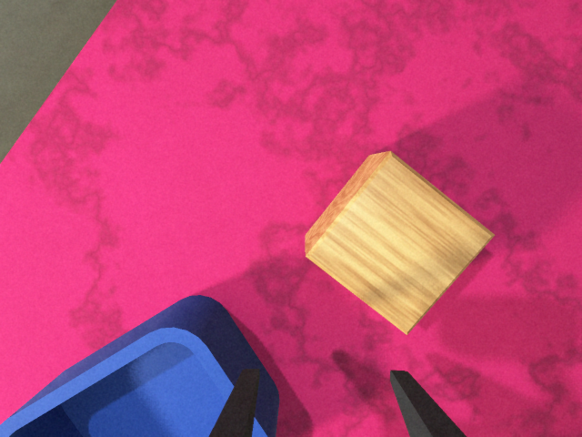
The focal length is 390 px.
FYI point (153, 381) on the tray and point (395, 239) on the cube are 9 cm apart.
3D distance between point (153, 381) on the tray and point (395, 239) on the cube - 9 cm
